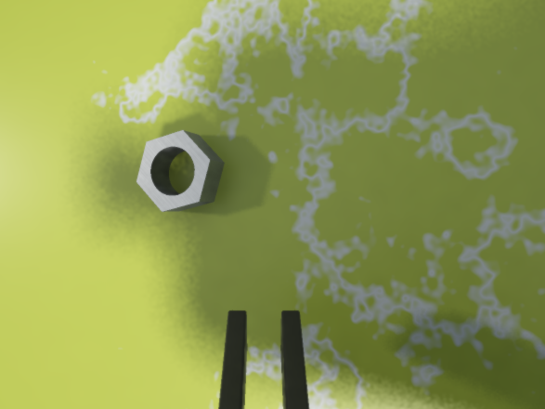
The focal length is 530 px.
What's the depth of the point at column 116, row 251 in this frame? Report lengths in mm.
130 mm
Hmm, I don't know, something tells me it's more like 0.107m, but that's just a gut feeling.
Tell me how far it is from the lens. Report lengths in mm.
130 mm
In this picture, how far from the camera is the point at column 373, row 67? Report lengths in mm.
112 mm
